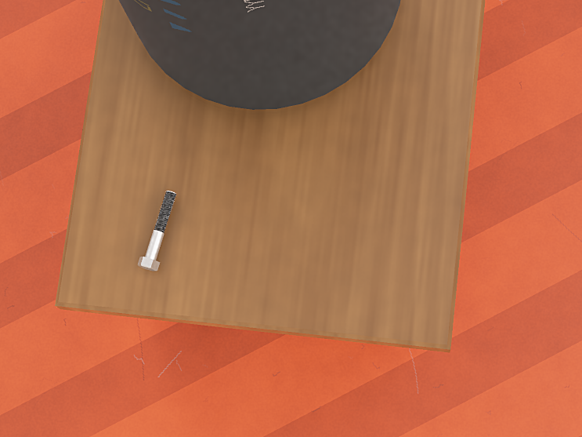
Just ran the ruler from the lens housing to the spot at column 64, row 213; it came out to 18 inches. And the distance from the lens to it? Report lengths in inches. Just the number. 18
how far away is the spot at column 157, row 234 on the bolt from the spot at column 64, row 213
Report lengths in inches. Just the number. 4.7
